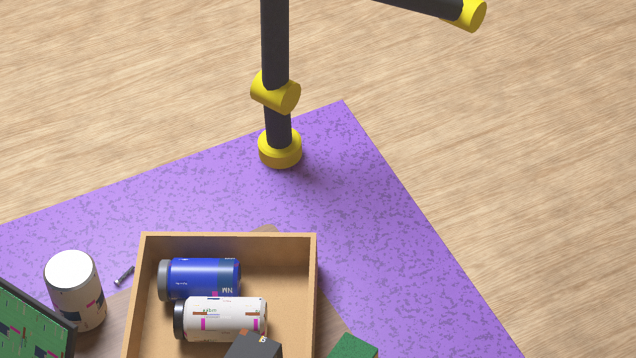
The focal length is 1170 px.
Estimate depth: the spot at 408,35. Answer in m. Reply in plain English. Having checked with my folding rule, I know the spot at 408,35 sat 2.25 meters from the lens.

The distance between the lens and the spot at 408,35 is 2.25 meters.

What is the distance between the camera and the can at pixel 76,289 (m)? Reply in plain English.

Relative to the camera, the can at pixel 76,289 sits at a depth of 1.18 meters.

